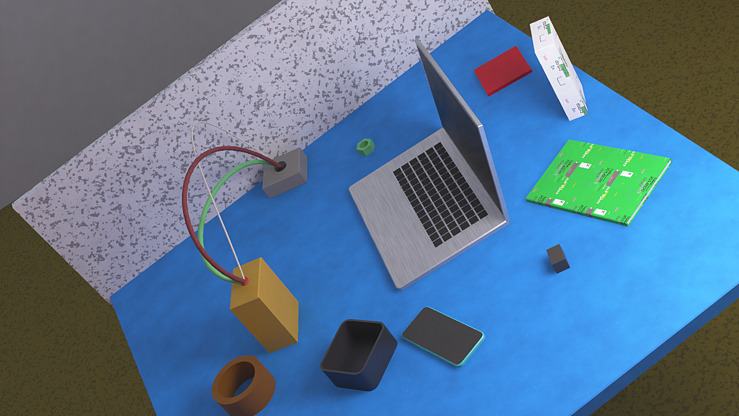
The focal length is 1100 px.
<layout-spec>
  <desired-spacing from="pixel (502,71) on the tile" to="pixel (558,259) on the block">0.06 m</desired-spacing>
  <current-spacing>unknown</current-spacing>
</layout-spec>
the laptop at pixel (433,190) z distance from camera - 2.08 m.
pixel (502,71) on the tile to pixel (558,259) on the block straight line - 0.58 m.
